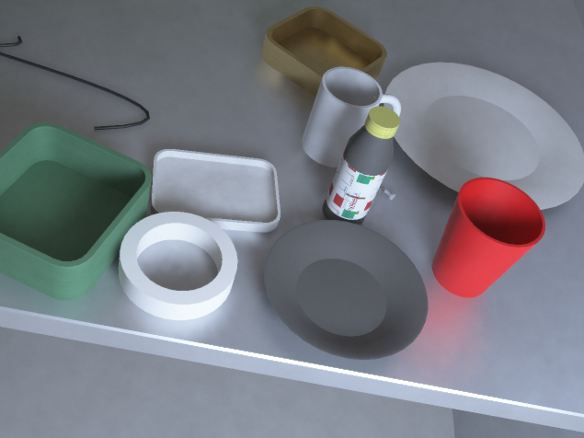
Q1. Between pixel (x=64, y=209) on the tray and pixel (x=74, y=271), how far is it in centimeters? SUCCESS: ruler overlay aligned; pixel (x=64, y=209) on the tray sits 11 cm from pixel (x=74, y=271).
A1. 11 cm.

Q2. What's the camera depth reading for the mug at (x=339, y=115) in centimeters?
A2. Approximately 78.1 cm.

